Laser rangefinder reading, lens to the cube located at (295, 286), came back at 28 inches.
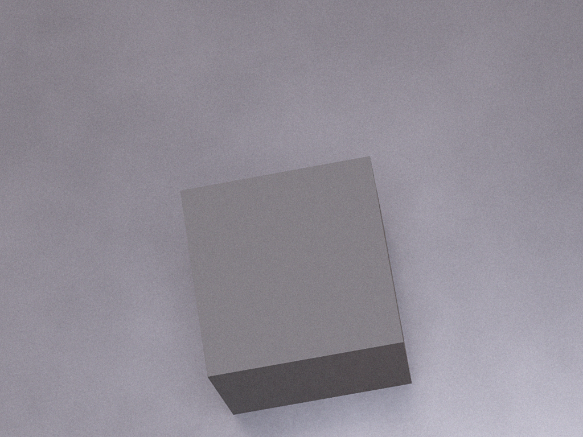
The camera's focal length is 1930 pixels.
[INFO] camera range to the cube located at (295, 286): 28 inches
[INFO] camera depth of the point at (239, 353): 27.8 inches
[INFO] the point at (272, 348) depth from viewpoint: 27.8 inches
